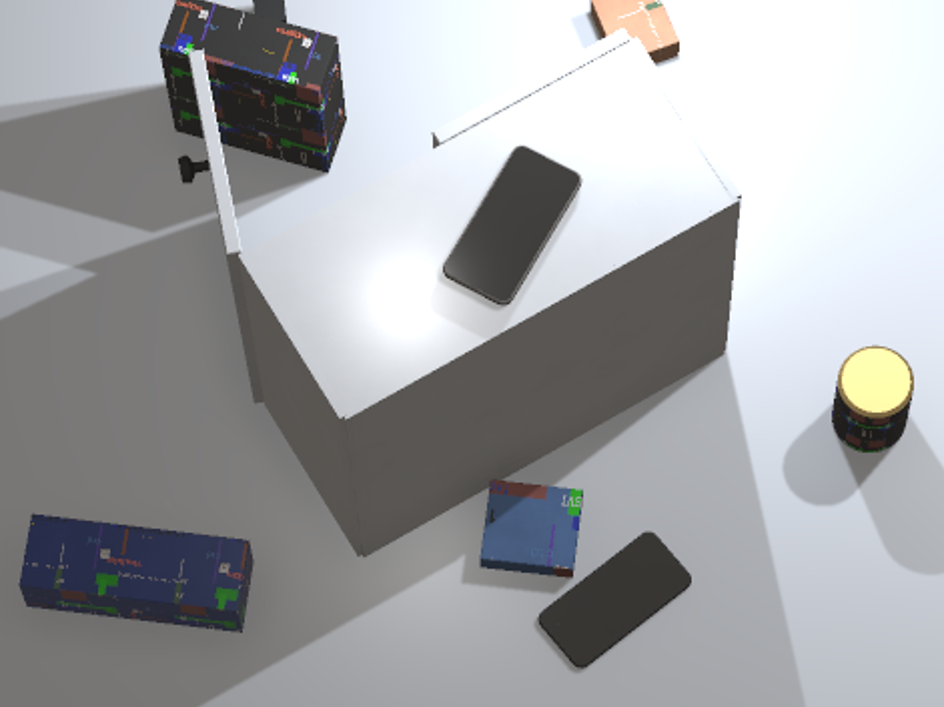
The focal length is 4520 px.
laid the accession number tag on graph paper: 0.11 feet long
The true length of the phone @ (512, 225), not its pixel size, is 0.5 feet.
